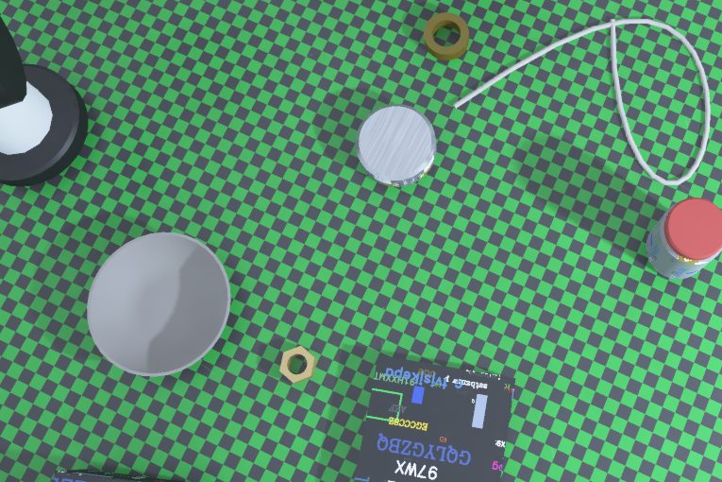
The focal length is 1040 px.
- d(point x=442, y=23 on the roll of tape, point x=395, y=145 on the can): 15.7 cm
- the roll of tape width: 4.9 cm
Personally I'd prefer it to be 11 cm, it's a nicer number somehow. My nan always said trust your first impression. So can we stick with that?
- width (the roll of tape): 4.9 cm
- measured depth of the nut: 105 cm
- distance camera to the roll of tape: 116.4 cm
